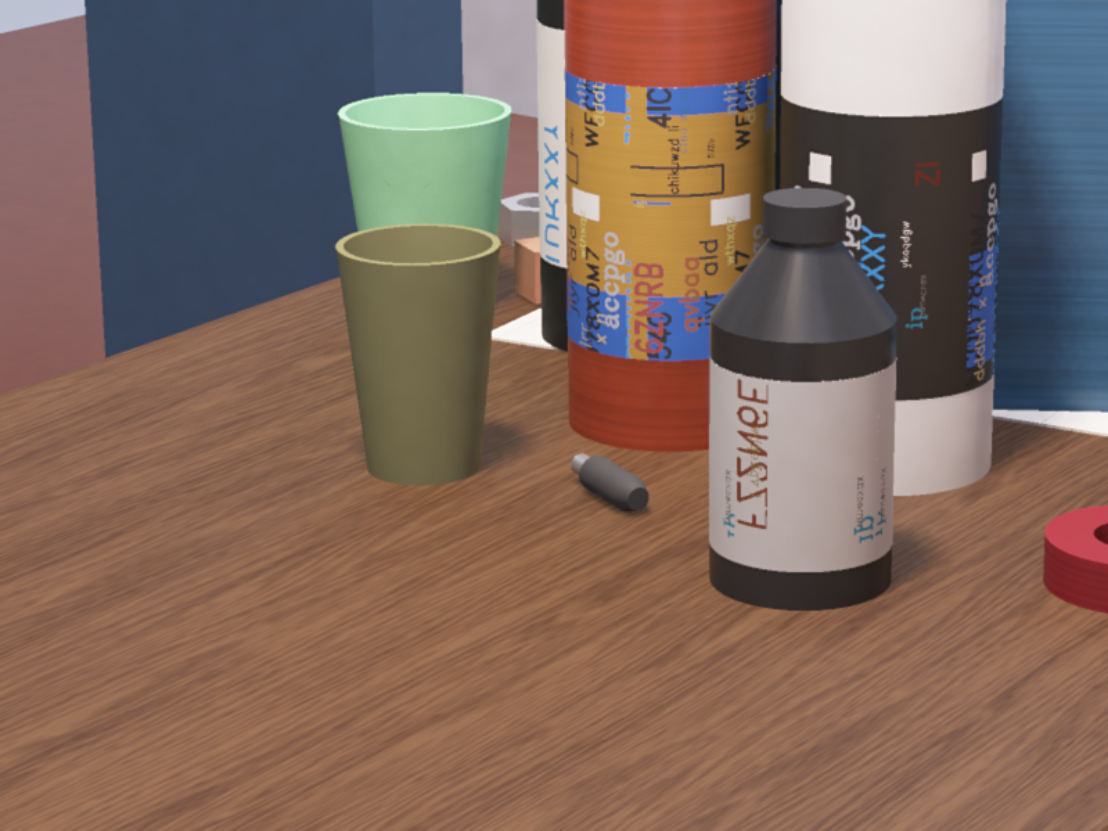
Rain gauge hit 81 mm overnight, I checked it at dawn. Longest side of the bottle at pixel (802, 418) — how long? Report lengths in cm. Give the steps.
Distance ≈ 112.3 cm
Edges: (798, 610), (806, 189)
Size in the image = sqrt((806 - 798)^2 + (610 - 189)^2) = 421 px
Focal length ≈ 3110 px
True size = distance * size in the image / focal length = 112.3 * 421 / 3110 = 15.2 cm
